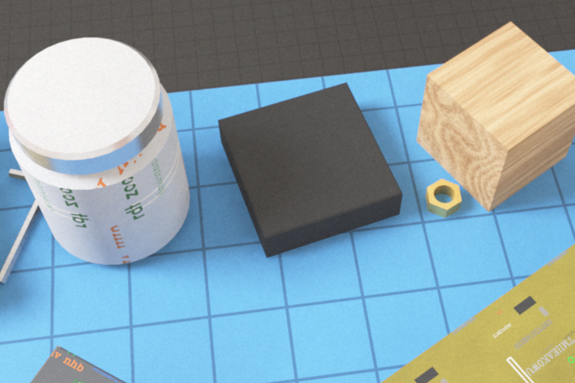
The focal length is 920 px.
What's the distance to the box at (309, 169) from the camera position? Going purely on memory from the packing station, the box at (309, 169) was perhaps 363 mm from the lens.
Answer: 456 mm
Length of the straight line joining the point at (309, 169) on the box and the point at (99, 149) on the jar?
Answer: 118 mm
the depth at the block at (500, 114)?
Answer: 428 mm
